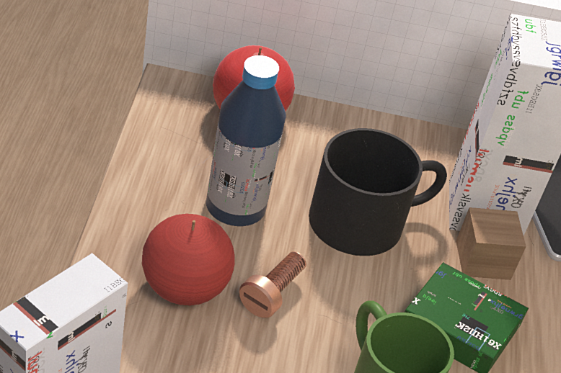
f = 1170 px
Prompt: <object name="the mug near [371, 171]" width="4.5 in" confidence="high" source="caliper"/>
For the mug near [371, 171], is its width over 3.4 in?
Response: Yes

